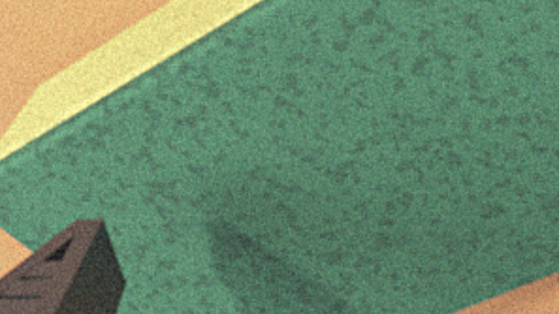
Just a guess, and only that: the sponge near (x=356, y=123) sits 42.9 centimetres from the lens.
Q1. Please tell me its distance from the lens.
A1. 11.8 centimetres

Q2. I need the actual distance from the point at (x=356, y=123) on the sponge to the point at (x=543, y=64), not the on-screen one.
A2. 3 centimetres

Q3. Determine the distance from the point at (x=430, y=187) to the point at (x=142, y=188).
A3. 4.9 centimetres

